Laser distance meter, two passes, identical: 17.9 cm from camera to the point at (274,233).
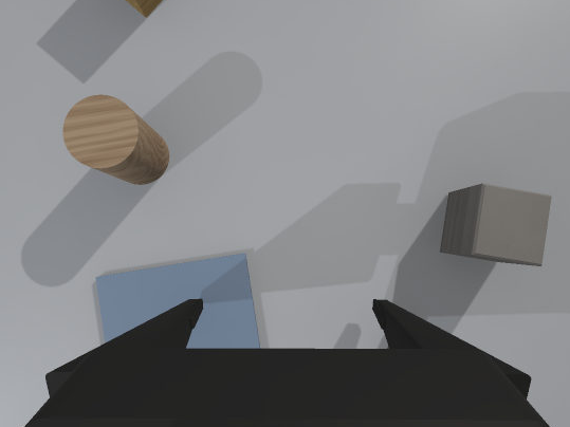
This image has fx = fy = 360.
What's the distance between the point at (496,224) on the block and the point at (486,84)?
8.3 cm

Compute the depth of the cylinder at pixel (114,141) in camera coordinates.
13.9 cm

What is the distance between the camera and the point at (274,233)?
17.9 cm

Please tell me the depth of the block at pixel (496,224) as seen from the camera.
15.1 cm

